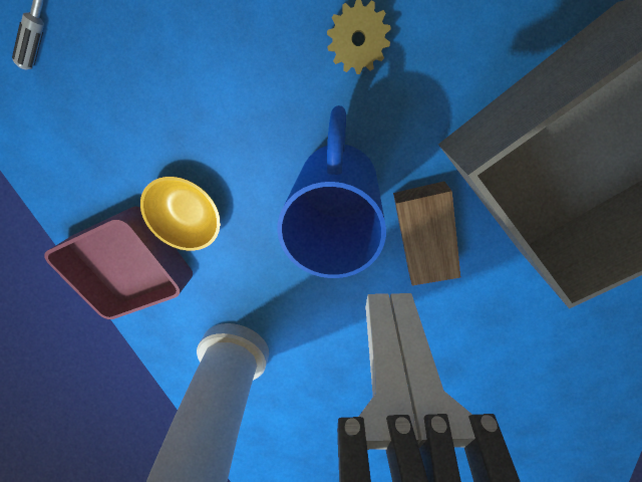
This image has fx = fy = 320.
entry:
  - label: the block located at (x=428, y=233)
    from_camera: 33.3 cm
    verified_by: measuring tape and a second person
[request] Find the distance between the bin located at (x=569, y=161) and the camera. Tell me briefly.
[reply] The bin located at (x=569, y=161) is at a depth of 30.9 cm.
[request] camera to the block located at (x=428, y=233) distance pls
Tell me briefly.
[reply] The camera sees the block located at (x=428, y=233) at a depth of 33.3 cm.
